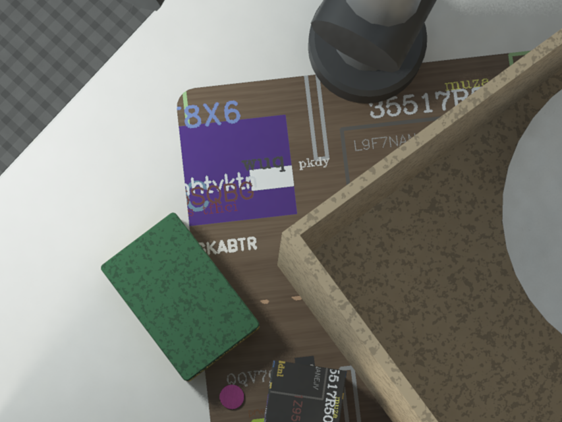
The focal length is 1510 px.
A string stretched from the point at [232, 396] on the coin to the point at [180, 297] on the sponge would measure 8.9 centimetres.
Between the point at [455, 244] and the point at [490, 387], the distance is 11.4 centimetres.
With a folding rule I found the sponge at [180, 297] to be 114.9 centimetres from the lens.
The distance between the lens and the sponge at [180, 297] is 114.9 centimetres.
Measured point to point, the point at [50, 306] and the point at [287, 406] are 22.2 centimetres apart.
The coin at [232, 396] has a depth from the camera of 116.8 centimetres.
